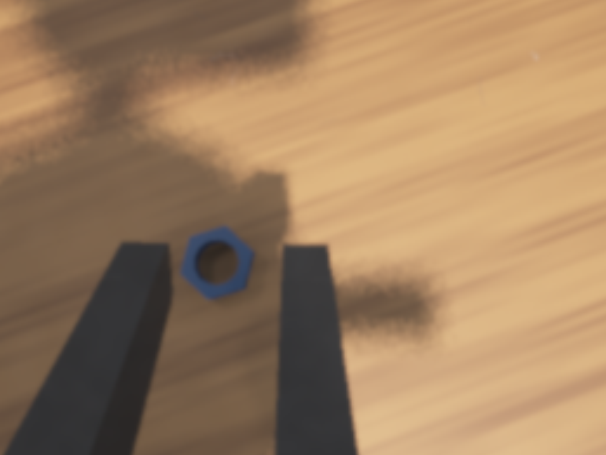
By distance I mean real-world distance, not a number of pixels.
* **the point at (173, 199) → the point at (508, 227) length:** 7 cm.
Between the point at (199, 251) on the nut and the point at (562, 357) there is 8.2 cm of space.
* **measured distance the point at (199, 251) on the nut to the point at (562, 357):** 8.2 cm.
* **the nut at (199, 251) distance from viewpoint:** 14.9 cm.
